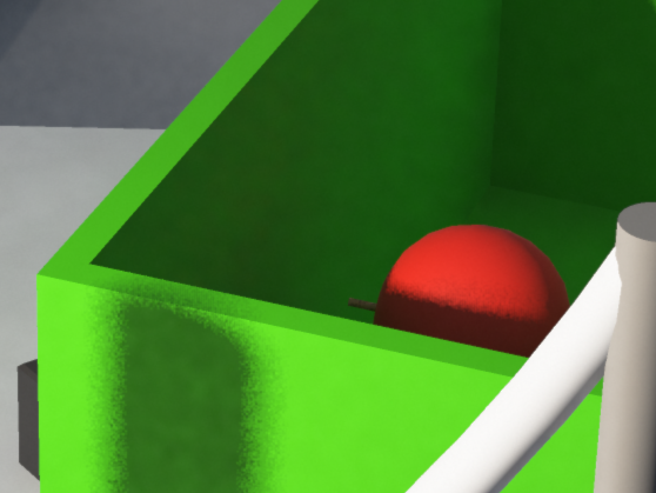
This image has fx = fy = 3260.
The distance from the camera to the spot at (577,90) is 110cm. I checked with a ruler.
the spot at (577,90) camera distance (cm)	110
